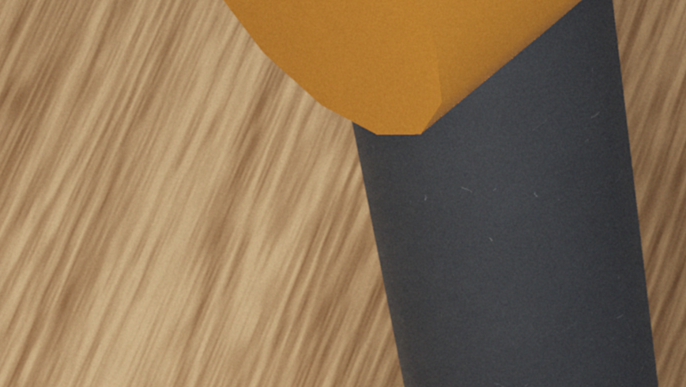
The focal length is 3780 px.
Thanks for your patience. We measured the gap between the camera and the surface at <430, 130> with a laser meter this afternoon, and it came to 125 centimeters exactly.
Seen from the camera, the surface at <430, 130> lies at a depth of 125 centimeters.
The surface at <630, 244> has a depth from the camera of 133 centimeters.
